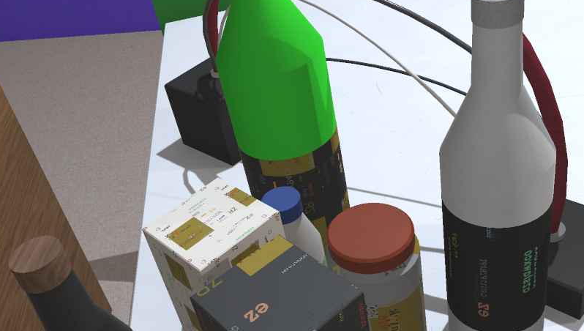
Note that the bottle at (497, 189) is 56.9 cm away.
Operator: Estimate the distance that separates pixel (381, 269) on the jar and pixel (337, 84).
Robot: 68.3 cm
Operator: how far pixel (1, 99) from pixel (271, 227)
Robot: 137.6 cm
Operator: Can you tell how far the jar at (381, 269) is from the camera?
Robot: 62.5 cm
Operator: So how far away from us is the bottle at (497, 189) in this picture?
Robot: 56.9 cm
